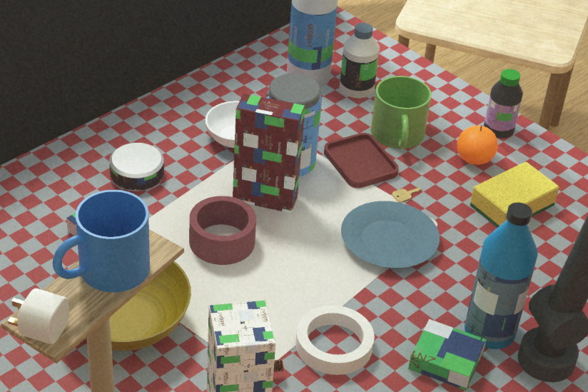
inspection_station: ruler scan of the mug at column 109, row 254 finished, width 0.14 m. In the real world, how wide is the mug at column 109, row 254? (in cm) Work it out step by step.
Physical size = 14.0 cm (as stated)
There's nothing to calculate: the width is 14.0 cm.
